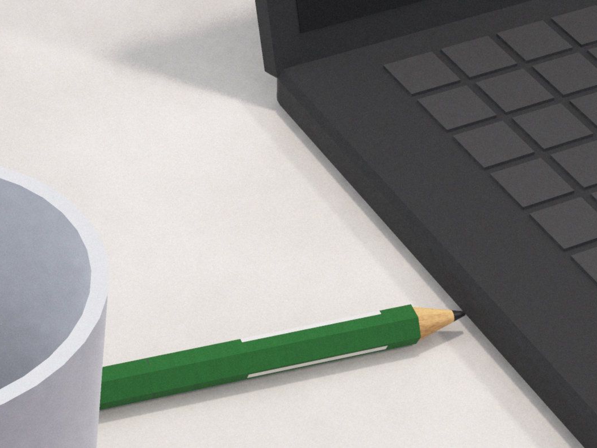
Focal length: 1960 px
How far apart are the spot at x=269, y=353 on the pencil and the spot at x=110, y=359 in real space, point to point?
4 centimetres
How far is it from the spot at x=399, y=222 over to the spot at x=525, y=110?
5.8 centimetres
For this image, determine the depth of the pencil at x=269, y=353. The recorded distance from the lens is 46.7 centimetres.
46.7 centimetres
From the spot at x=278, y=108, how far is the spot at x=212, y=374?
12 centimetres
